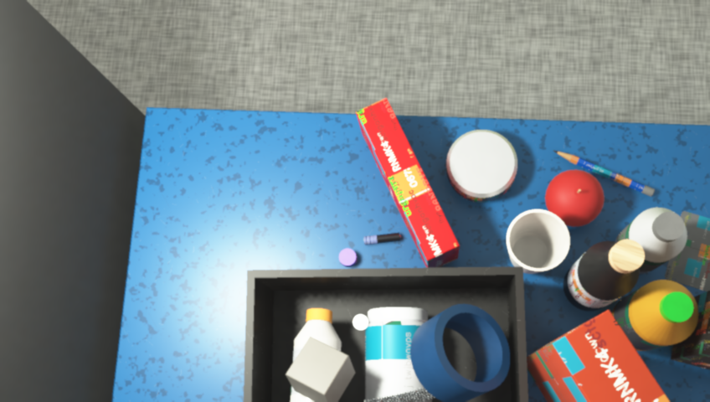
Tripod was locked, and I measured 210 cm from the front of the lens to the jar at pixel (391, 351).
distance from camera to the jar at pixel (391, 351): 210 cm.
